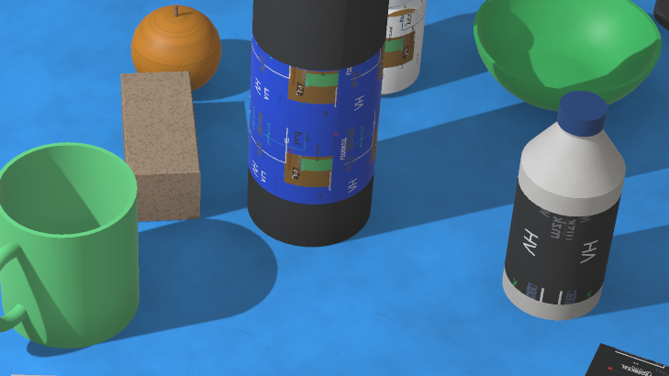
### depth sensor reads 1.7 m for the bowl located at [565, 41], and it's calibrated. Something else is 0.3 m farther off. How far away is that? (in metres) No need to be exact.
It works out to 2 m.

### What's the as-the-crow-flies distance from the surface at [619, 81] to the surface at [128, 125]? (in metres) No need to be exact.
It comes to 0.4 m.

